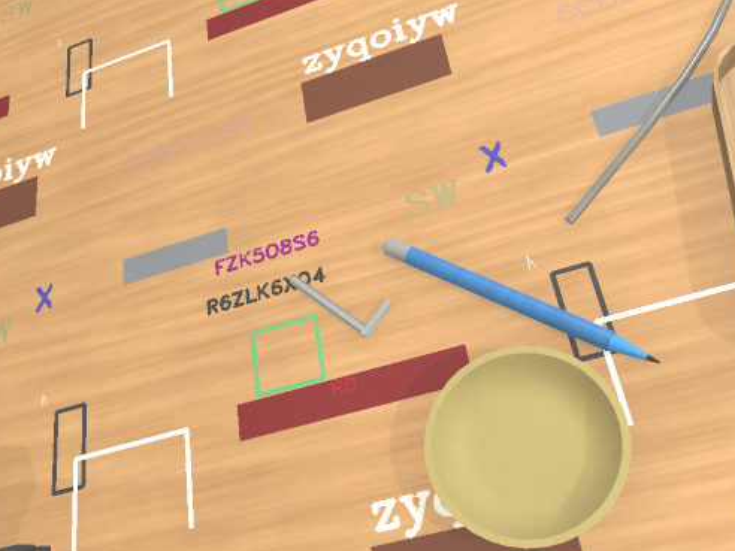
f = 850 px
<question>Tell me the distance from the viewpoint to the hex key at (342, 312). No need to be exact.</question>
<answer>approximately 38 cm</answer>
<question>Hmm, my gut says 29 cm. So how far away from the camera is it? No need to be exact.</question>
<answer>approximately 38 cm</answer>
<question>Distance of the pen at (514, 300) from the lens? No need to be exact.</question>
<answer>approximately 36 cm</answer>
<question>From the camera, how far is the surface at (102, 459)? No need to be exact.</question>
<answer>approximately 39 cm</answer>
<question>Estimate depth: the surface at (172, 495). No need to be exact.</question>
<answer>approximately 38 cm</answer>
